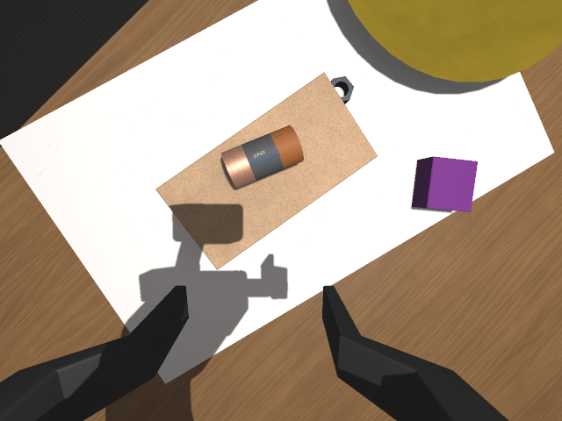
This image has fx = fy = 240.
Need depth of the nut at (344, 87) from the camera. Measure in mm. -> 204 millimeters.
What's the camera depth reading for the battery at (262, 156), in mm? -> 152 millimeters.
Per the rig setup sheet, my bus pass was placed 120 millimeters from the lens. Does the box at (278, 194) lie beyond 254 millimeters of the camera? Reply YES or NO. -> NO.
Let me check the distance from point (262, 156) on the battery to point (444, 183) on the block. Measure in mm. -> 155 millimeters.
